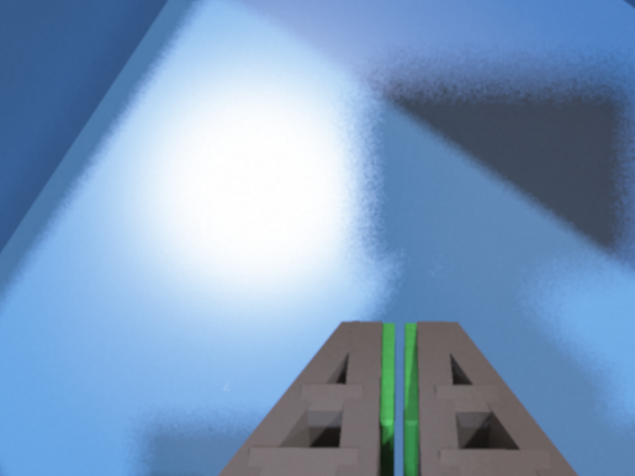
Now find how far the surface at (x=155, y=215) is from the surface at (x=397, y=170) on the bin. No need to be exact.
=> About 0.05 metres.
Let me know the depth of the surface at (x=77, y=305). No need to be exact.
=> About 0.17 metres.
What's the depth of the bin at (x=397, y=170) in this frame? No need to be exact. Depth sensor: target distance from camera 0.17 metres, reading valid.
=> 0.17 metres.
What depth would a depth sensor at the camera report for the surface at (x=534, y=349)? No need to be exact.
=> About 0.17 metres.
